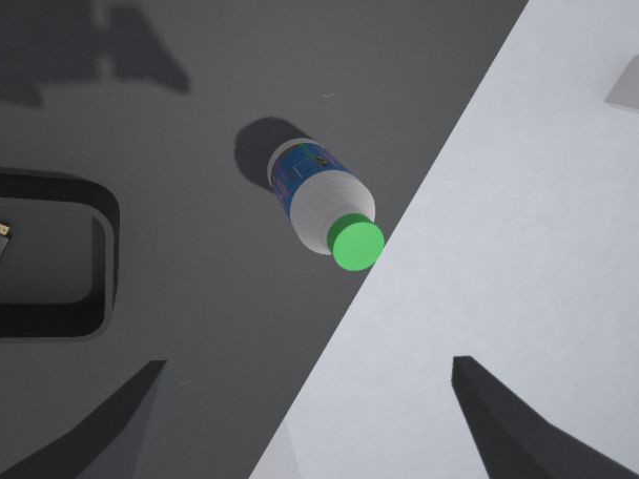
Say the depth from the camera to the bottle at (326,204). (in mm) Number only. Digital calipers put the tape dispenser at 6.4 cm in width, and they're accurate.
278
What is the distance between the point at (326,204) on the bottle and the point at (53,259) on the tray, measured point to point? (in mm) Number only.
222
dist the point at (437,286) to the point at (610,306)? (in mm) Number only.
846
